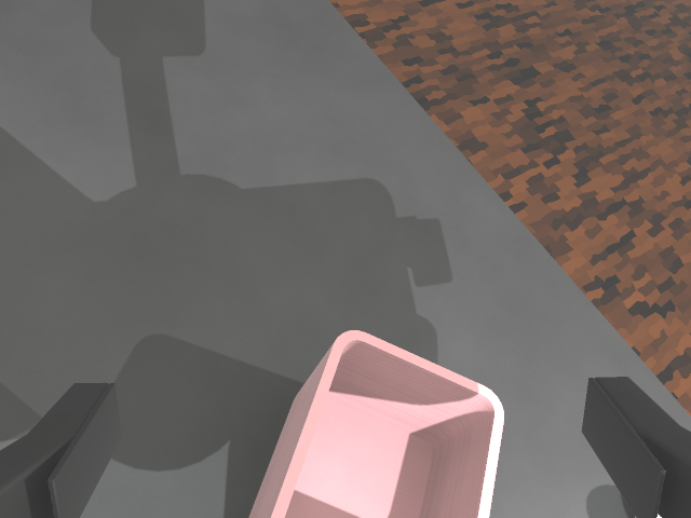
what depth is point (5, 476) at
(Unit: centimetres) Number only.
11.5

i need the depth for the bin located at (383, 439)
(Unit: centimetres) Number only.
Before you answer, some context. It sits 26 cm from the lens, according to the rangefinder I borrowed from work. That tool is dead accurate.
26

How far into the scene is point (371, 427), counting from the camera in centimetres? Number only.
26.1

